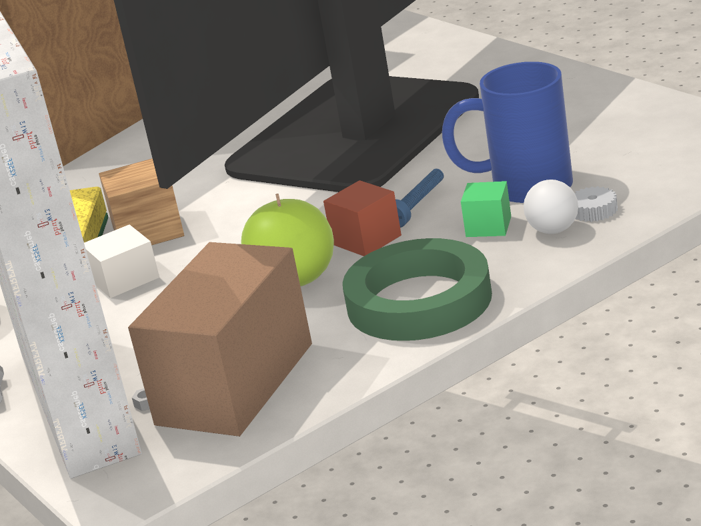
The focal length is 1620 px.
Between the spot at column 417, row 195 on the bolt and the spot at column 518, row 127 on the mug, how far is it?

approx 10.6 centimetres

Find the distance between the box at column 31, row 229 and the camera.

The depth is 101.6 centimetres.

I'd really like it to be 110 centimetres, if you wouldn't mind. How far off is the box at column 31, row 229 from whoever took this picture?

About 101.6 centimetres.

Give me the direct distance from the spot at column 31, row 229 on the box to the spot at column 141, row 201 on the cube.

Estimated: 35.4 centimetres.

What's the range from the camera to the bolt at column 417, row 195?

Its depth is about 135.7 centimetres.

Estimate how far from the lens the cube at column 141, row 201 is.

Somewhere near 136.8 centimetres.

